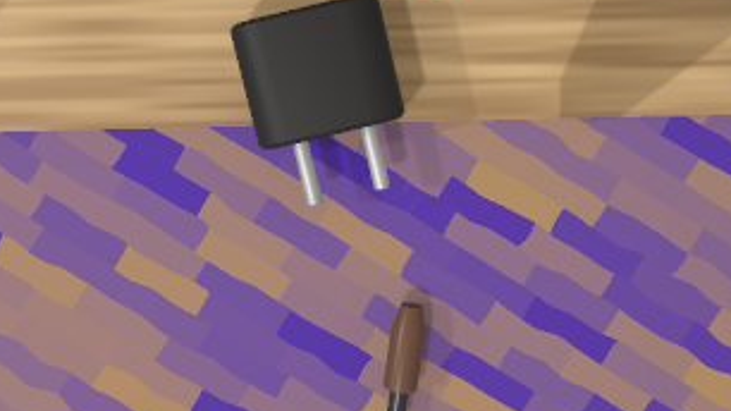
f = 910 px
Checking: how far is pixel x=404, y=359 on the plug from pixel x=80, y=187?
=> 105 mm.
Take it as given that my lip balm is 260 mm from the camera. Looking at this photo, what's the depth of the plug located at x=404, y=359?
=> 263 mm.
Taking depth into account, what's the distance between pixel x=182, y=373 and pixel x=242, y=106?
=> 81 mm.
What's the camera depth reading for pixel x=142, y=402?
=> 277 mm.
